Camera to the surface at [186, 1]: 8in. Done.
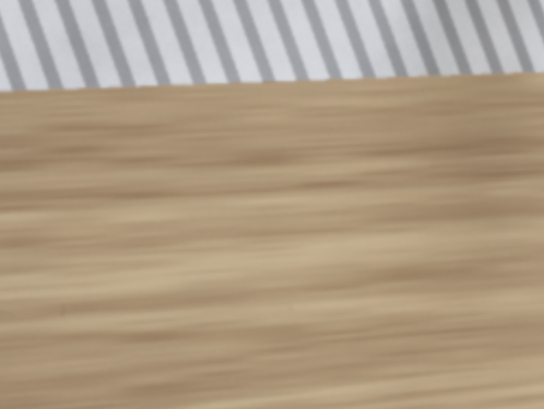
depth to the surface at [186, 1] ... 8in
